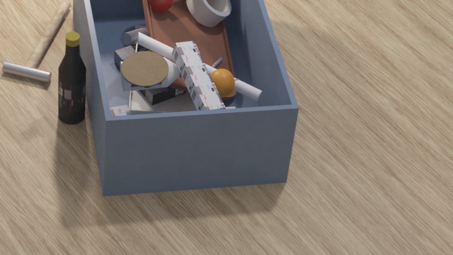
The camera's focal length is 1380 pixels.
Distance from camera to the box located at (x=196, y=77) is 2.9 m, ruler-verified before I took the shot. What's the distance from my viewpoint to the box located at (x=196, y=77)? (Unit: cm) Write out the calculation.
Distance from the camera = 290.0 cm (from the question)
Answer: 290.0 cm
